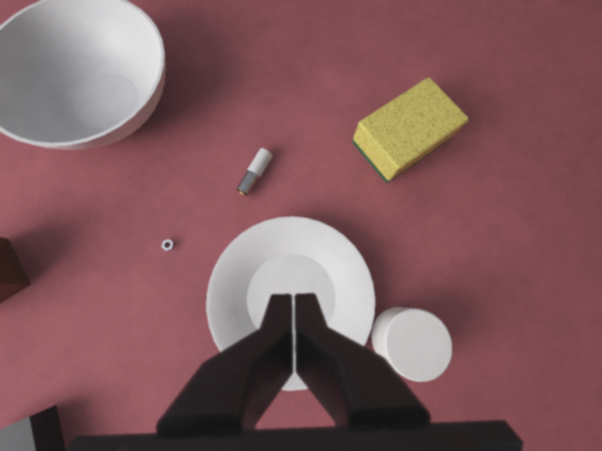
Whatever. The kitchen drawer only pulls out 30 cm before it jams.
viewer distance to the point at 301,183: 30.2 cm
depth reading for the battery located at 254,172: 28.9 cm
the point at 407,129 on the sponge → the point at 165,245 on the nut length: 26 cm
